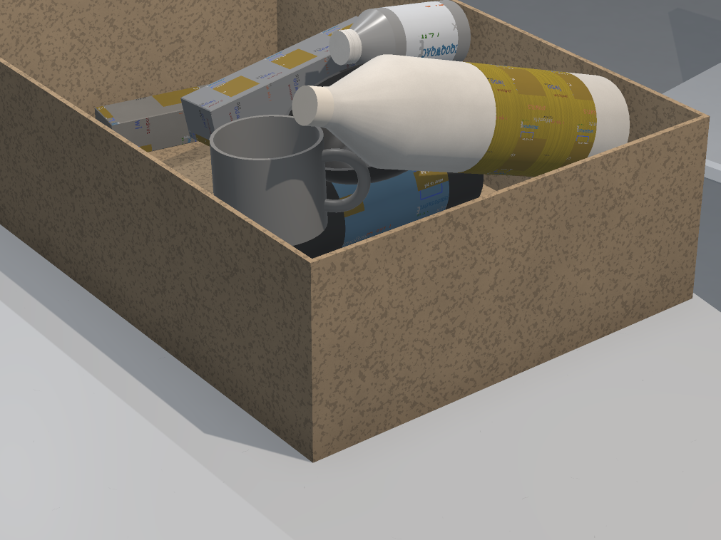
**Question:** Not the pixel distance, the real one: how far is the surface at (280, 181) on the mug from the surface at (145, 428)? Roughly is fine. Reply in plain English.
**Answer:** Measured in 3D, the distance from the surface at (280, 181) on the mug to the surface at (145, 428) is 0.2m.

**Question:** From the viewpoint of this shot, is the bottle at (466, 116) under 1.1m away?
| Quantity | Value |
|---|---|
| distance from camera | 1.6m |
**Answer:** No

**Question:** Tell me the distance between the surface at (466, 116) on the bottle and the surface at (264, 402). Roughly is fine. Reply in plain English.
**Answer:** Straight-line distance, the surface at (466, 116) on the bottle to the surface at (264, 402): 0.3m.

